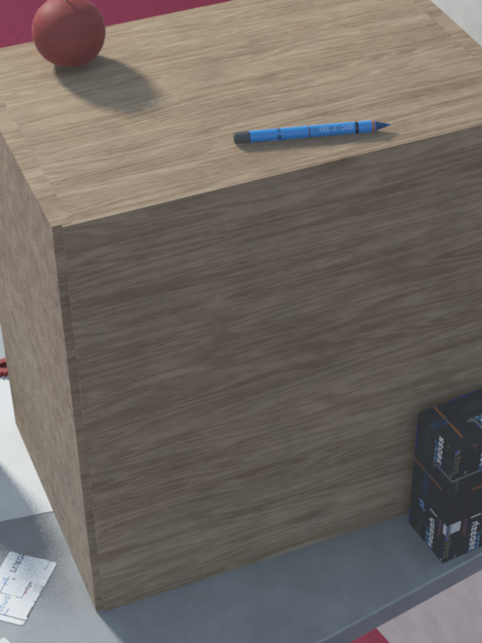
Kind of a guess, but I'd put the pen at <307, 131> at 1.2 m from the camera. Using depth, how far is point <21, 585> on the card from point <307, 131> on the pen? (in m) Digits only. 0.57
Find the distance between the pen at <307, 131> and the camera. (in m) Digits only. 1.26
